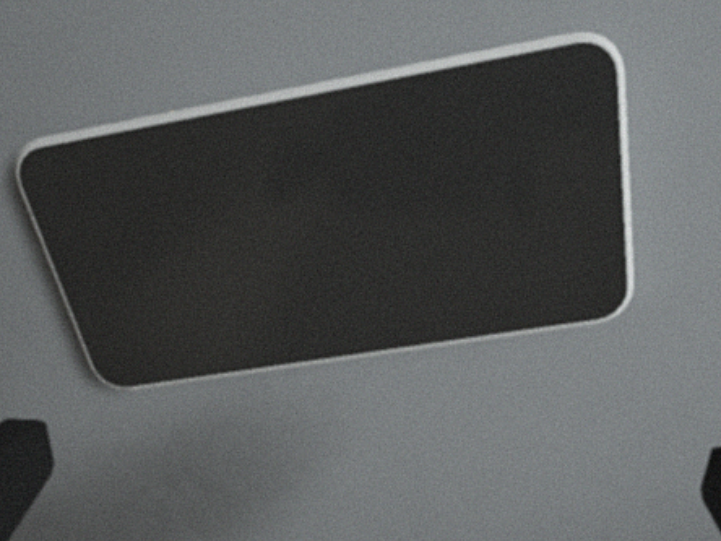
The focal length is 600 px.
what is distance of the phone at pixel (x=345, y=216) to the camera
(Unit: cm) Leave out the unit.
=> 14.9
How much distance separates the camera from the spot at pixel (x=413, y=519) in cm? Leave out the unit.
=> 19
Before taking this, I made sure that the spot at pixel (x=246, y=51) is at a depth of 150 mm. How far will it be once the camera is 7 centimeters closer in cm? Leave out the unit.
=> 8
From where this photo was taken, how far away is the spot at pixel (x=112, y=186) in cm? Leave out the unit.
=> 15.6
